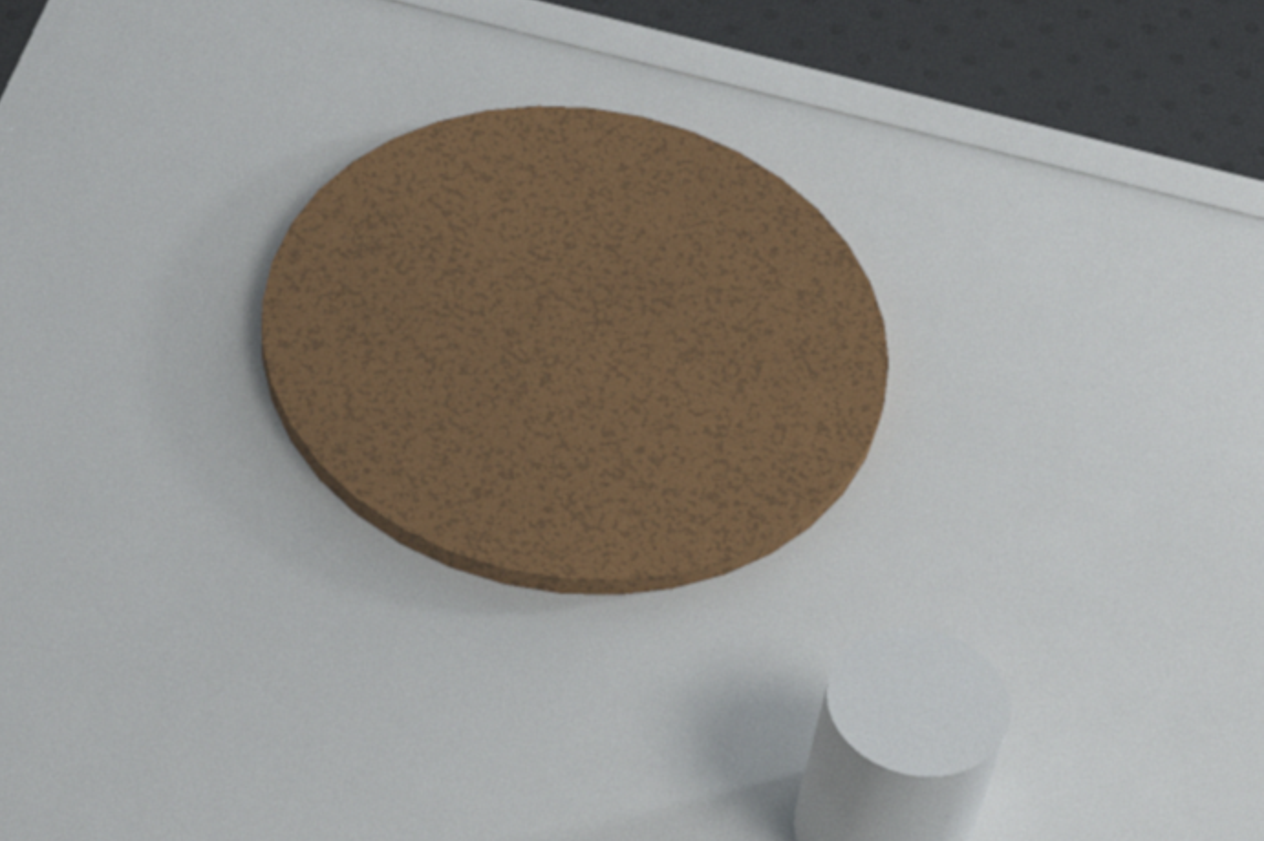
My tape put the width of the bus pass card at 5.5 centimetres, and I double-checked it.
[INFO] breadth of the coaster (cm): 10.1
